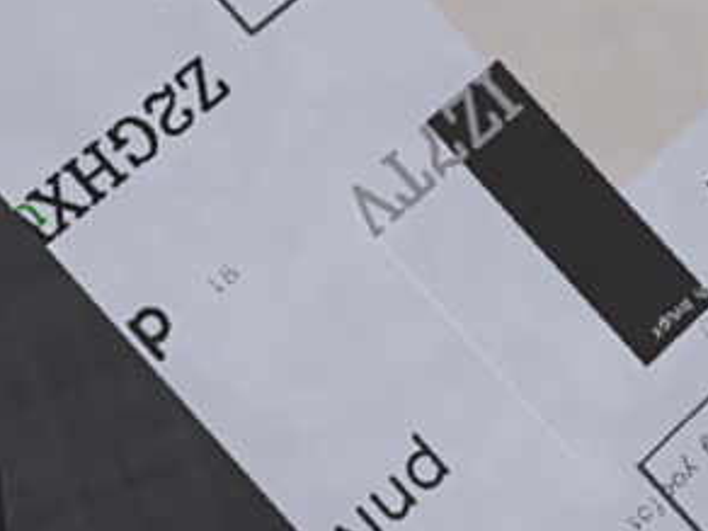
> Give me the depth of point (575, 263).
Maybe 220 millimeters.
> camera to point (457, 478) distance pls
About 215 millimeters.
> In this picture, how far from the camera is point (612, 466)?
The camera is 217 millimeters from point (612, 466).
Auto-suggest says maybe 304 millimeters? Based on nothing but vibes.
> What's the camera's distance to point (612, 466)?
217 millimeters from the camera.
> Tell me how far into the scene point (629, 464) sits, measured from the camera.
Maybe 217 millimeters.
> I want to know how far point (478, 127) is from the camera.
Looks like 222 millimeters.
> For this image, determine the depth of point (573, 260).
About 220 millimeters.
